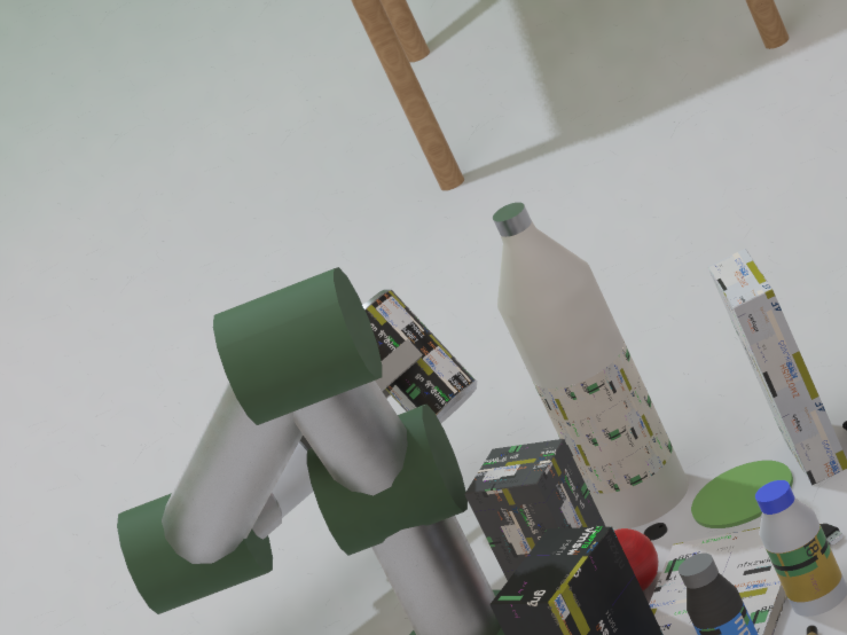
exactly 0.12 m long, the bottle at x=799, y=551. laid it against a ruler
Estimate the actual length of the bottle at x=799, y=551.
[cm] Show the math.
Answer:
True size ≈ 12.0 cm (given)
There's nothing to calculate: the length is 12.0 cm.
